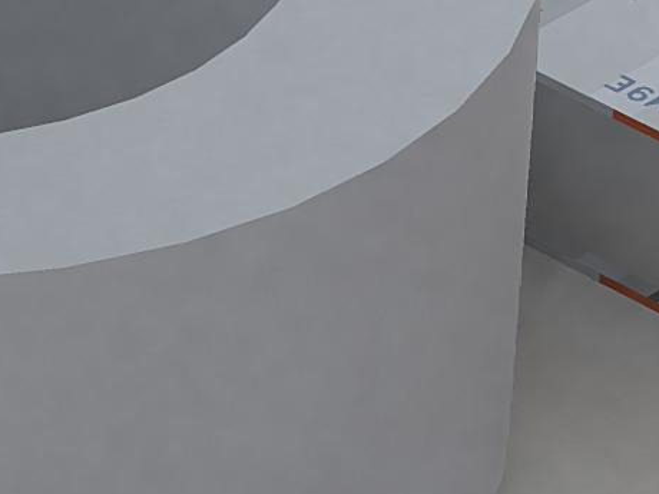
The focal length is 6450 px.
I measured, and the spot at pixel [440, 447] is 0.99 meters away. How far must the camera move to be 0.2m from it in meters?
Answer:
0.79m
